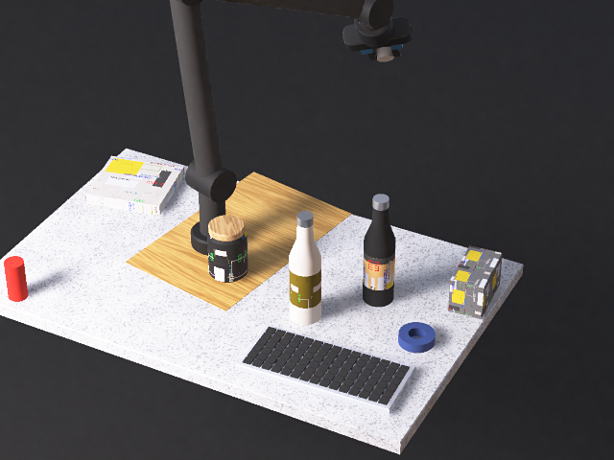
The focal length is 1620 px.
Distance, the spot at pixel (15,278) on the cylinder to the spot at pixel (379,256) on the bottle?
About 0.69 metres.
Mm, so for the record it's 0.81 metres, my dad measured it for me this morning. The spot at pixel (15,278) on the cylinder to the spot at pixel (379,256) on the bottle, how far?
0.81 metres
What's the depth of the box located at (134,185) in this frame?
The depth is 3.97 metres.
